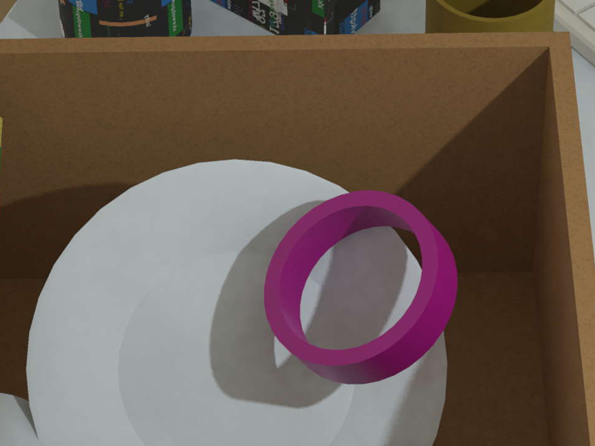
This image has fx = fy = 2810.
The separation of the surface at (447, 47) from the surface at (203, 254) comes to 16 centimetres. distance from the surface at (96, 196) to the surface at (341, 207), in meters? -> 0.17
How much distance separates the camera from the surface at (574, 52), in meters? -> 1.65
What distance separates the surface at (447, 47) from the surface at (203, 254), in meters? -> 0.16
